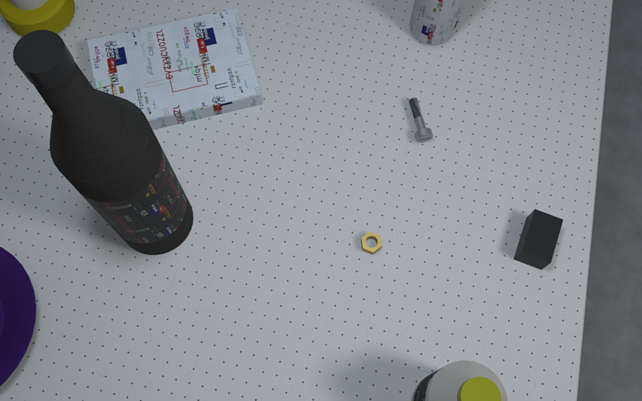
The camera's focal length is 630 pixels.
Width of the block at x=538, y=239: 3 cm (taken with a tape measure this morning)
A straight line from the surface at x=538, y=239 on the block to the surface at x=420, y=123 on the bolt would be 15.2 cm long.
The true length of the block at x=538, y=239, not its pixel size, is 4.7 cm.
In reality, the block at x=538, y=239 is 3 cm wide.
